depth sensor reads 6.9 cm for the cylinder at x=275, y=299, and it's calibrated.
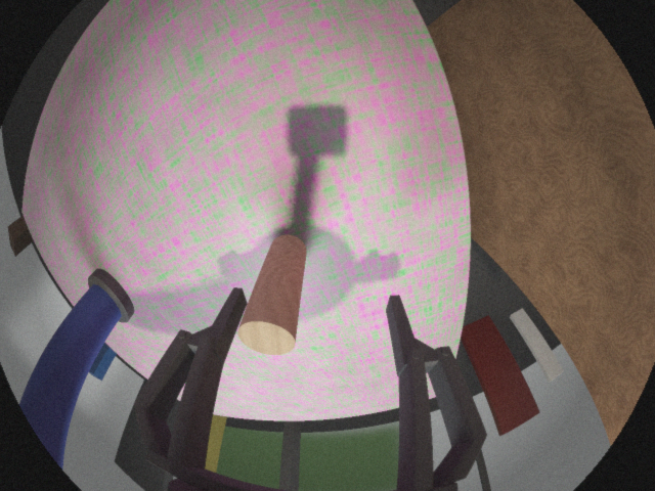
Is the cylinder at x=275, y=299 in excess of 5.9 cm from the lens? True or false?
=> True
